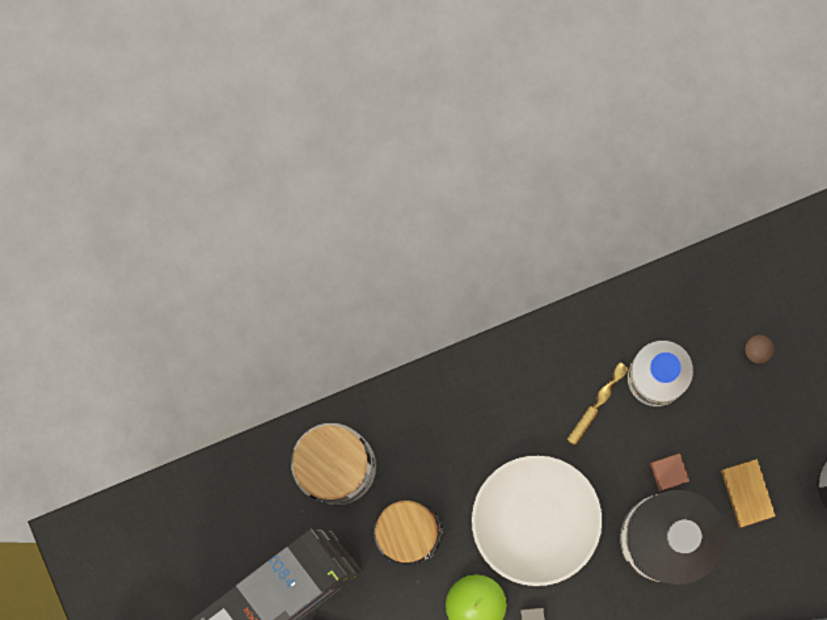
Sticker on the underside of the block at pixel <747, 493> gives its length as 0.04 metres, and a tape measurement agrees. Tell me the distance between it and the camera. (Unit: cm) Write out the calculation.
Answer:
Real size = 4.0 cm (from the question)
Opposite edges: (739, 466), (757, 521)
Size in pixels = √((757 - 739)² + (521 - 466)²) = 58 px
Focal length ≈ 2420 px
Distance from the camera = focal length · real size / size in pixels = 2420 · 4.0 / 58 = 166.9 cm
